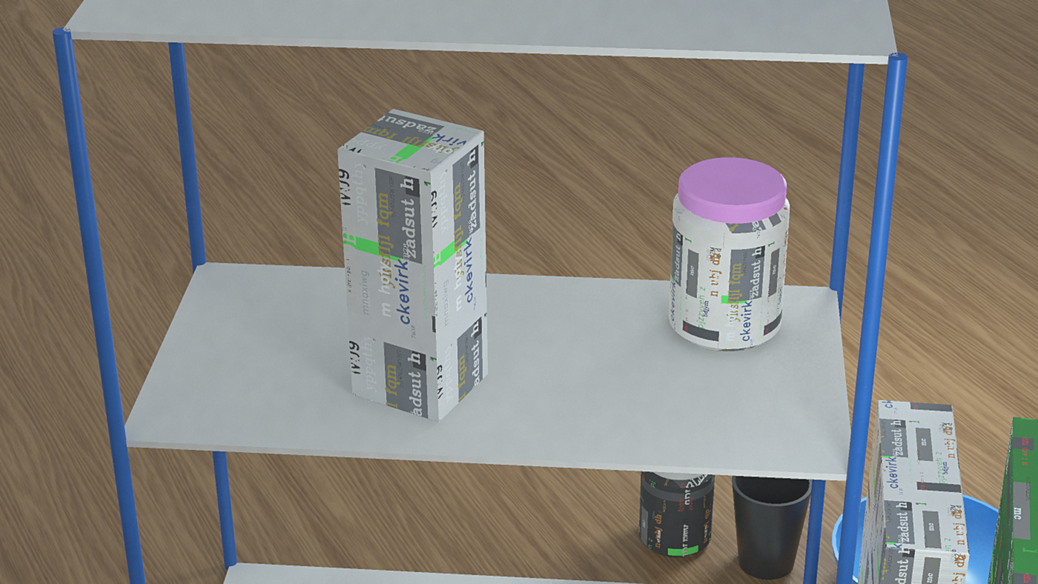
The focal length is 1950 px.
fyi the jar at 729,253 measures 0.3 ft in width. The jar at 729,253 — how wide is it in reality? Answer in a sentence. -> The answer is 0.3 ft.
